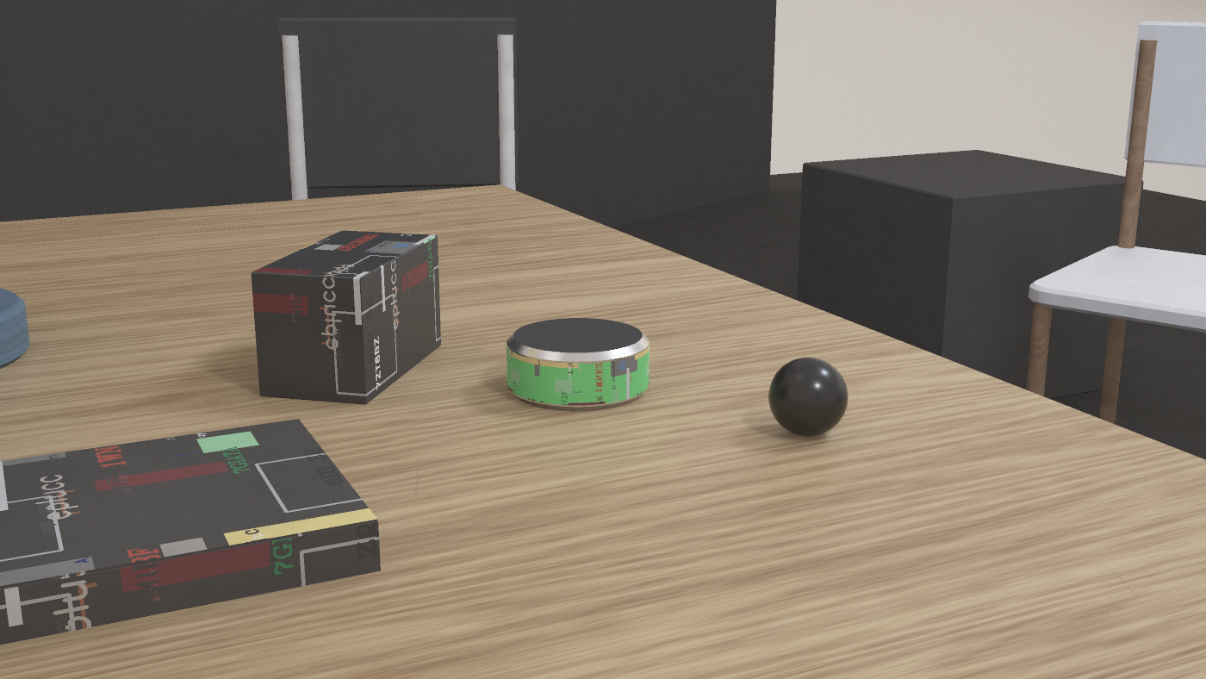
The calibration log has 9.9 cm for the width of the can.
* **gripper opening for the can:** 9.9 cm.
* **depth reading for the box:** 91.4 cm.
